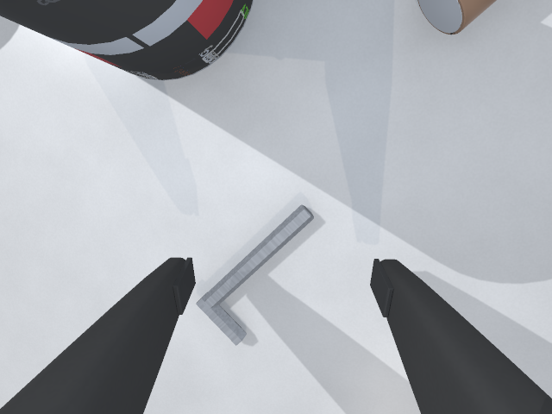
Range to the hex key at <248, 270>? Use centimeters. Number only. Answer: 10.9
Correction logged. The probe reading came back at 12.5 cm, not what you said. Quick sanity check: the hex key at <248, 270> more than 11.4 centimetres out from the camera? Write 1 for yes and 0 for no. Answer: 1
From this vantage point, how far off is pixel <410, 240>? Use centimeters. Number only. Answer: 11.9
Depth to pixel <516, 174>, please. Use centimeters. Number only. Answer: 10.9
